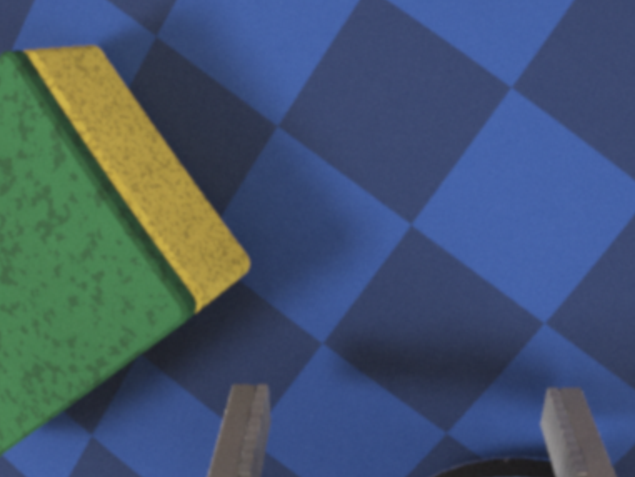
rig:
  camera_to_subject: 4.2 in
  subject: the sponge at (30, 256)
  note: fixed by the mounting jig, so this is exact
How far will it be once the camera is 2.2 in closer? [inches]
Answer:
2 in.
